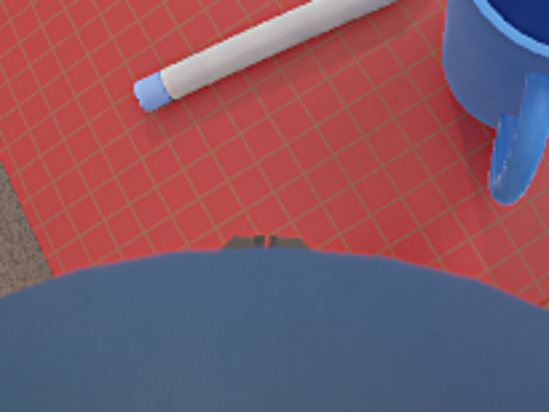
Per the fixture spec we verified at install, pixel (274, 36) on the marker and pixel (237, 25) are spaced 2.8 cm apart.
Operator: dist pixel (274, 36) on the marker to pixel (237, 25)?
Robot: 2.8 cm
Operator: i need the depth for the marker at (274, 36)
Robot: 28.8 cm
